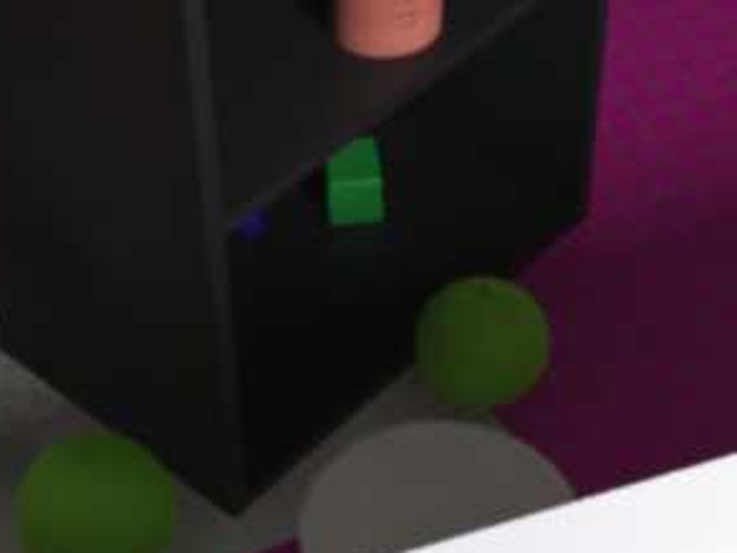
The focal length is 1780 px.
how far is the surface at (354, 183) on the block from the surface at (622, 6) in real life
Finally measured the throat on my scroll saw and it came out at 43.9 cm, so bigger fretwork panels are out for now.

29 cm

